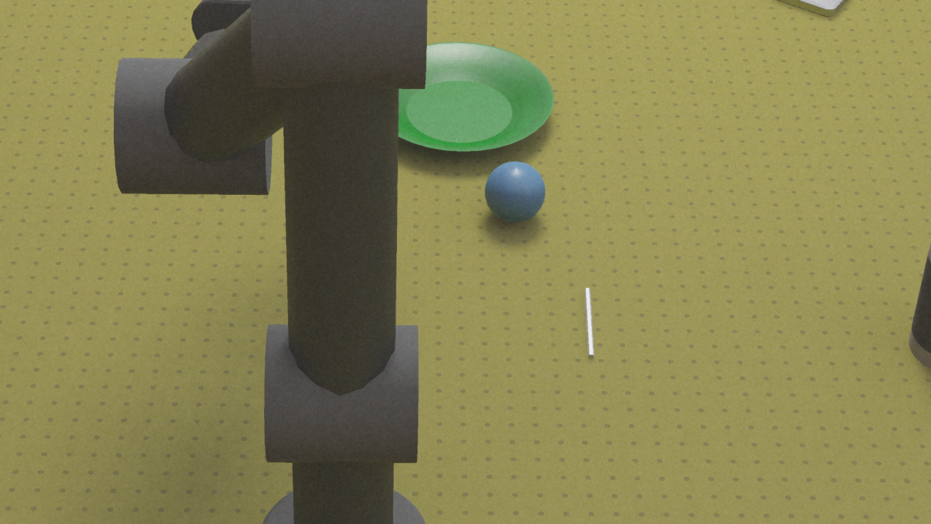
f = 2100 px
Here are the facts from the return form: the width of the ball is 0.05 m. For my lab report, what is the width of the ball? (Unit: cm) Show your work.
Physical span ≈ 5.0 cm (as stated)
There's nothing to calculate: the width is 5.0 cm.
